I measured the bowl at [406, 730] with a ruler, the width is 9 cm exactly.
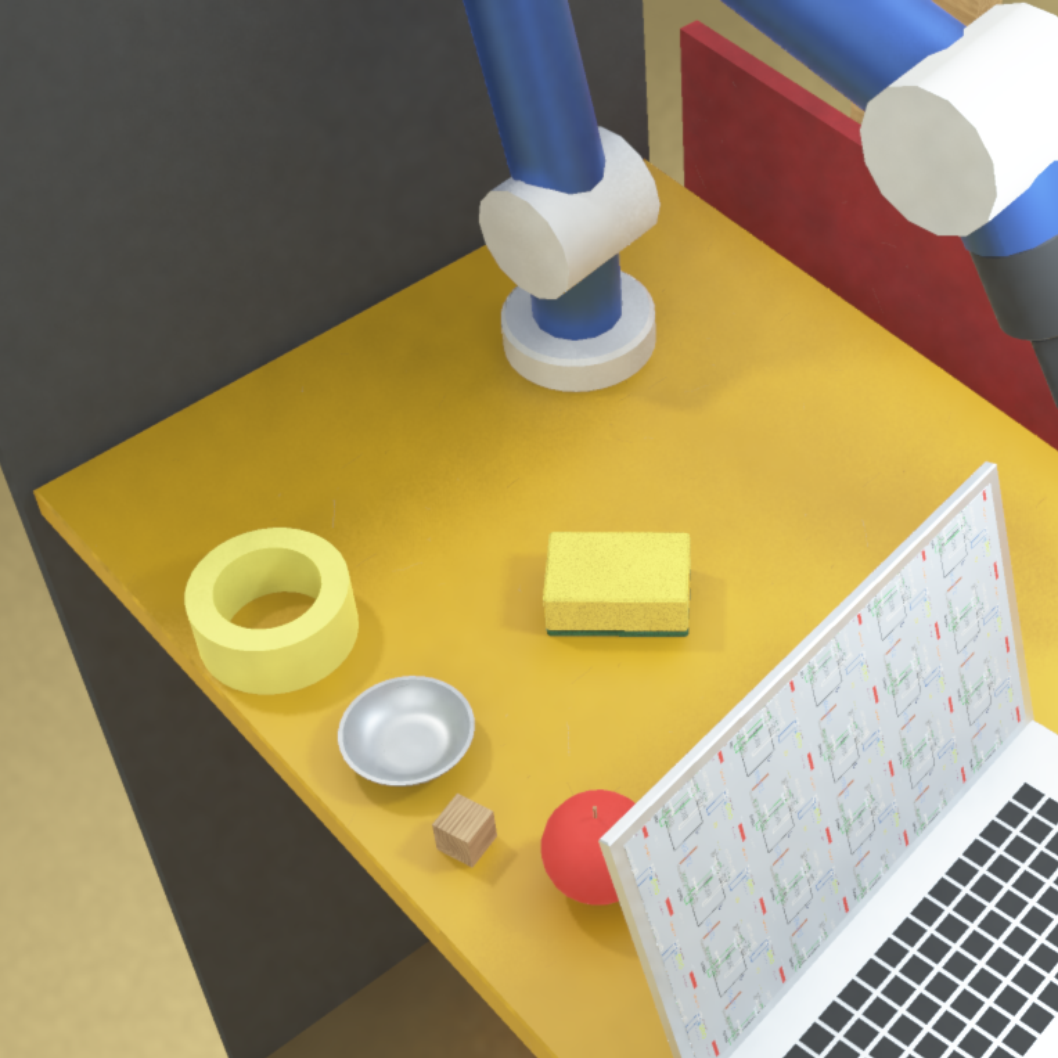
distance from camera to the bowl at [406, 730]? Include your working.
Physical size = 9.0 cm, as given
Edges: (338, 731), (472, 731)
Size in pixels = 472 - 338 = 134 px
Focal length ~ 2060 px
Depth = focal length * physical size / size in pixels = 2060 * 9.0 / 134 = 138.4 cm
